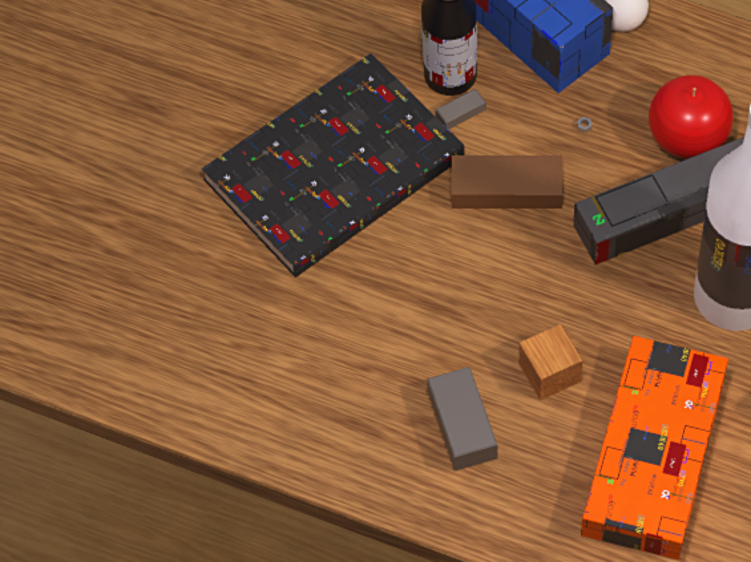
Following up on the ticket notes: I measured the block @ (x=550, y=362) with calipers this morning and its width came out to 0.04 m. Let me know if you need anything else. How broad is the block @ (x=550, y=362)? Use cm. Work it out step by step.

True size = 4.0 cm (from the question)
So the width is 4.0 cm.
